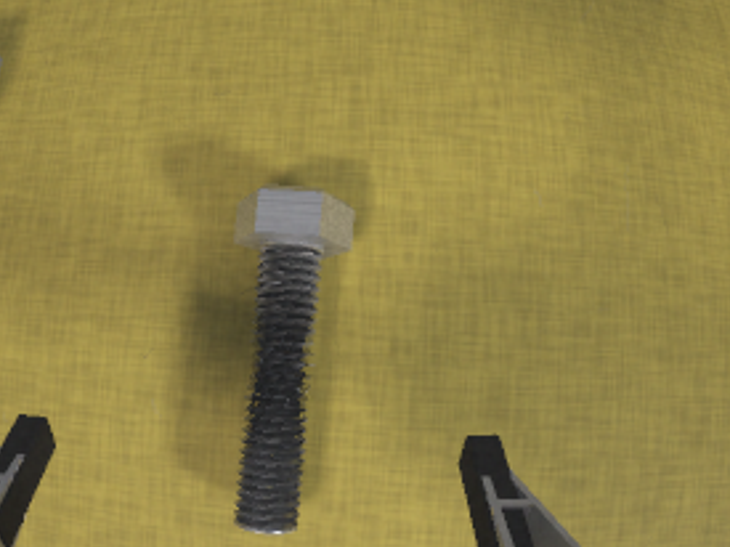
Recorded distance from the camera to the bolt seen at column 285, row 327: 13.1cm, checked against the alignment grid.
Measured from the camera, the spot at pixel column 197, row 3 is 16.6cm away.
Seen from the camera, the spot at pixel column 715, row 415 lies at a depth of 14.8cm.
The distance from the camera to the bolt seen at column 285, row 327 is 13.1cm.
